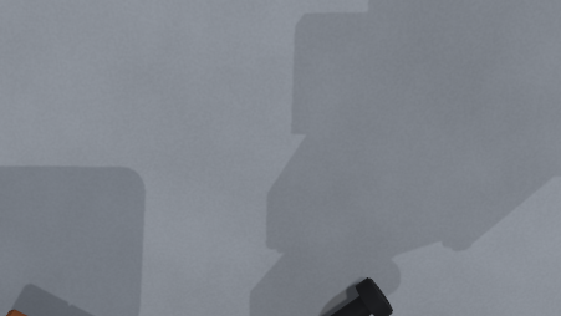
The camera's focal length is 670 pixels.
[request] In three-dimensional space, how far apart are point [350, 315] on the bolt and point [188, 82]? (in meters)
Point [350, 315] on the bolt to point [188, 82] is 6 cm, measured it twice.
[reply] 0.06 m
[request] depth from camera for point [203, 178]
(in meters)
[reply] 0.141 m
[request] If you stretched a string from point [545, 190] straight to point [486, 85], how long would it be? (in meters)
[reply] 0.027 m
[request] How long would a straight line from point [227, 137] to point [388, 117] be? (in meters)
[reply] 0.033 m
